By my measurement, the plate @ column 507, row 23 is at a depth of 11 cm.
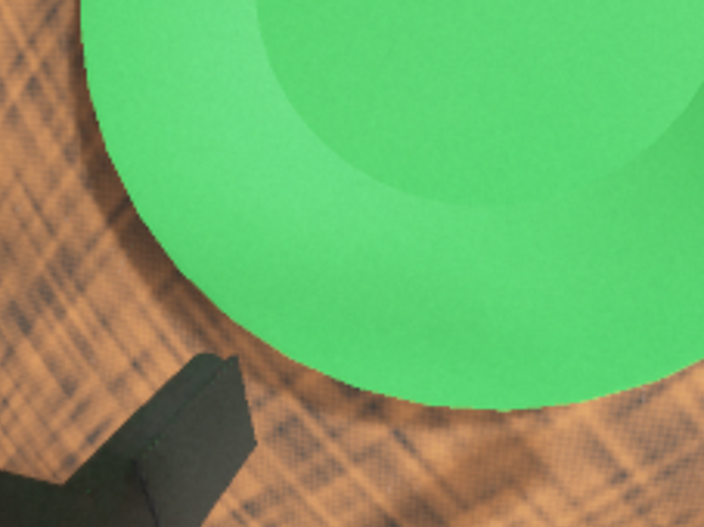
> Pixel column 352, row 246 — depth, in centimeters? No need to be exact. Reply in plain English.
The depth is 12 cm.
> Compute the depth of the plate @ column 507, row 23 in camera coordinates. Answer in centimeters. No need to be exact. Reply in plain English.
The camera is 11 cm from the plate @ column 507, row 23.
